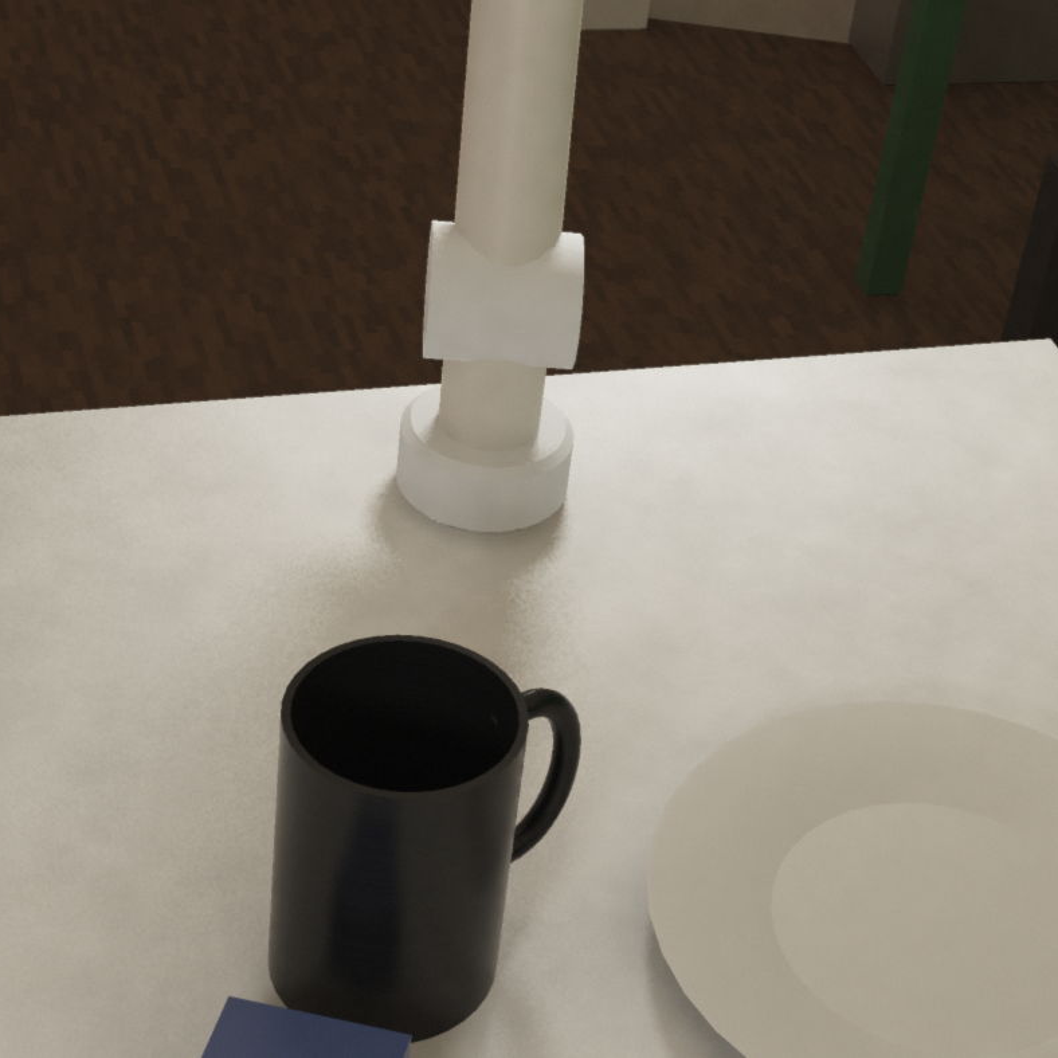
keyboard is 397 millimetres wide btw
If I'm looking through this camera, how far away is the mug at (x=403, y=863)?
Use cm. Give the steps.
Physical span ≈ 12.8 cm
Endpoints: (350, 1021), (454, 644)
Span in the image = √((454 - 350)² + (1021 - 644)²) = 391 px
Focal length ≈ 2430 px
Distance = focal length × physical span / span in the image = 2430 × 12.8 / 391 = 79.5 cm
